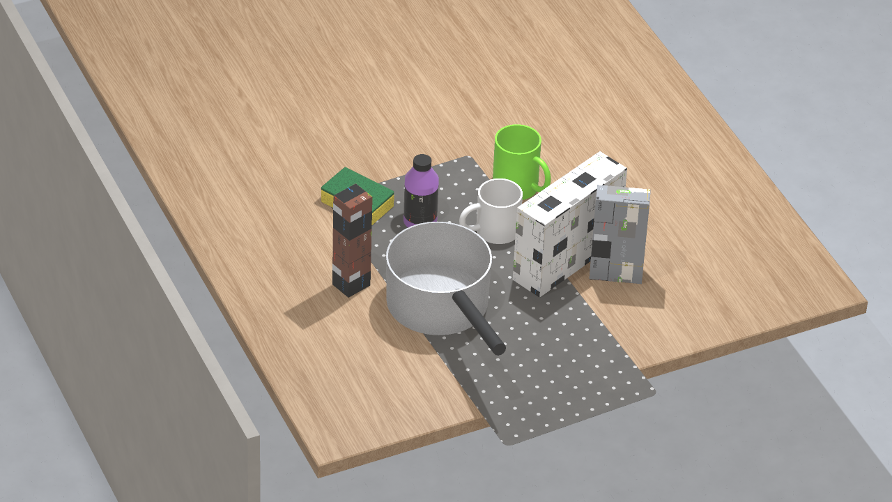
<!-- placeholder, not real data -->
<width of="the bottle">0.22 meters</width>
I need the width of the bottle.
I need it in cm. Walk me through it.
Distance ≈ 533.0 cm
Endpoints: (404, 190), (437, 191)
Apparent span = sqrt((437 - 404)^2 + (191 - 190)^2) = 33 px
Focal length ≈ 3240 px
True span = distance * apparent span / focal length = 533.0 * 33 / 3240 = 5.4 cm
